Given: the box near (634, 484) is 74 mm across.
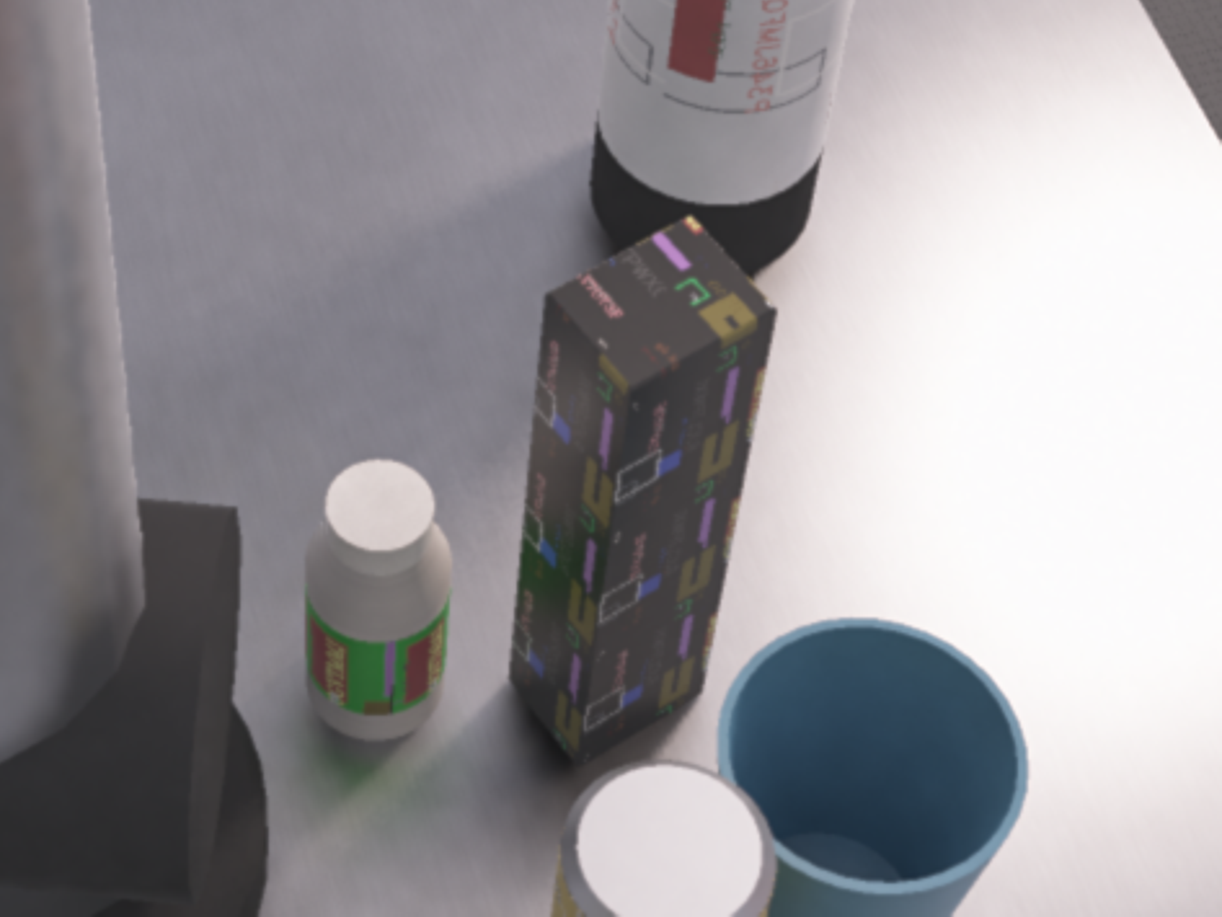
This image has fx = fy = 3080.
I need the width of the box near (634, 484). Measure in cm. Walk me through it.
True size = 7.4 cm (given)
So the width is 7.4 cm.
